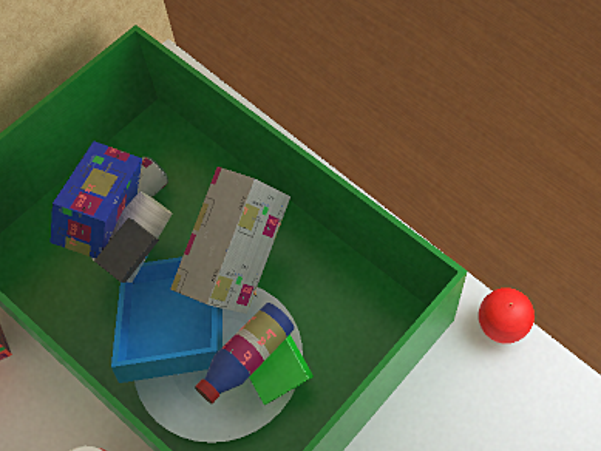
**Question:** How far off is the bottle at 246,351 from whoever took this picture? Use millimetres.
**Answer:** 1095

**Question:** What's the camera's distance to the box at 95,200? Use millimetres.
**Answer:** 1141

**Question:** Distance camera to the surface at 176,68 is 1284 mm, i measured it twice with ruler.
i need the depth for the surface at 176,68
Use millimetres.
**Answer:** 1284

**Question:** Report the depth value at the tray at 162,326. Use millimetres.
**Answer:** 1210

